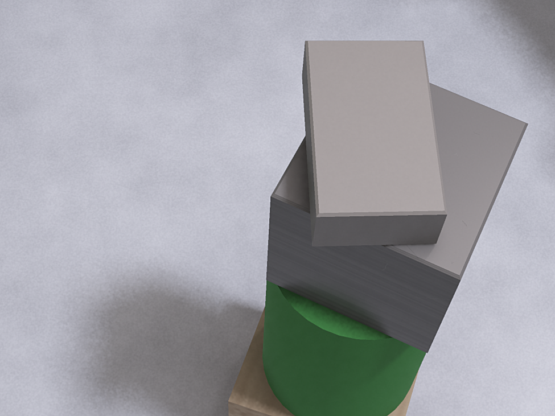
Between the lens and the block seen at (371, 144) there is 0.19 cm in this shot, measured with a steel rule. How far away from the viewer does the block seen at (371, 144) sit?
About 0.19 m, going by the photo. Is 0.19 cm a typo?
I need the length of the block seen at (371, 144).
0.042 m
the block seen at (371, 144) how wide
0.025 m
